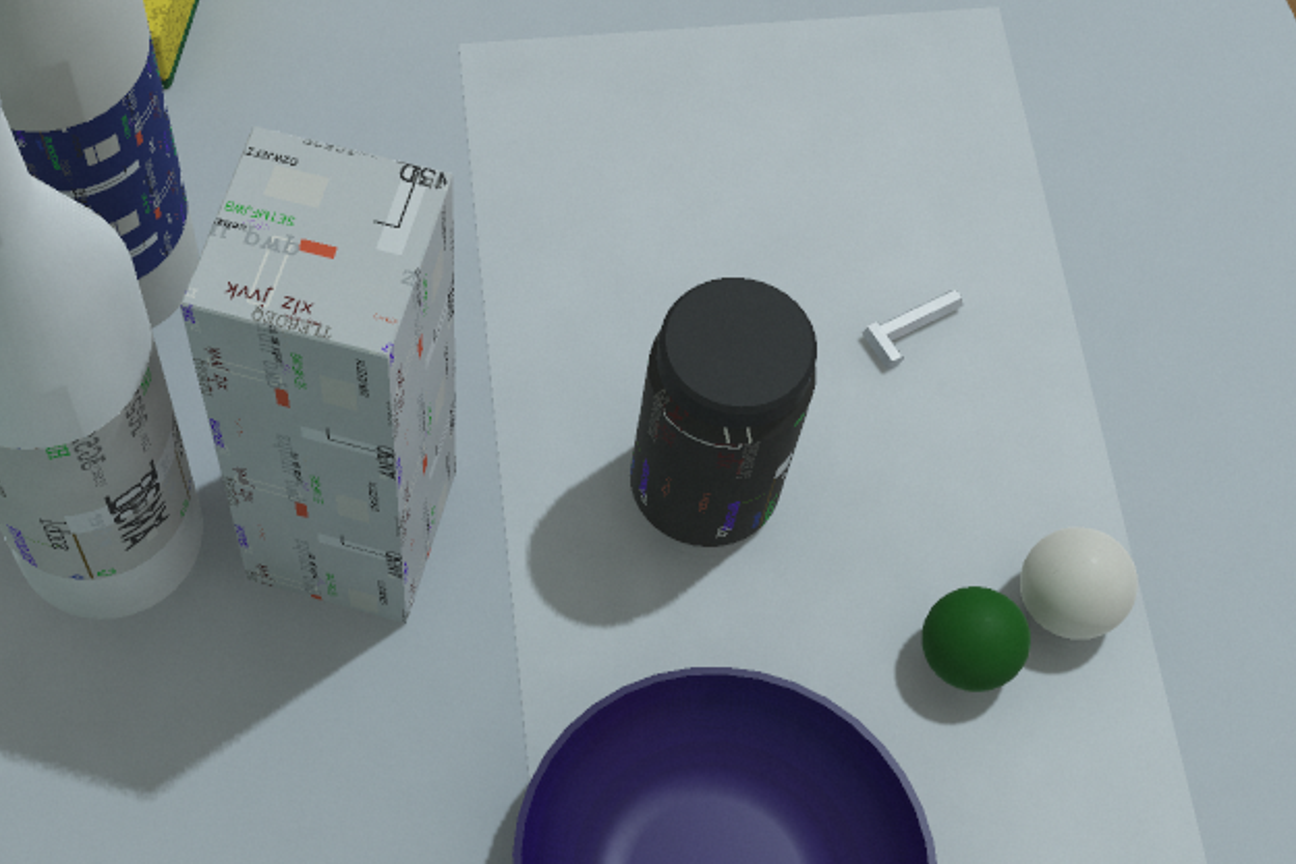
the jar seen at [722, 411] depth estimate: 70.4 cm
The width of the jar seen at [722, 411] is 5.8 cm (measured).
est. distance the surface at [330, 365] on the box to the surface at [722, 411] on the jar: 16 cm
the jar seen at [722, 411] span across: 5.8 cm
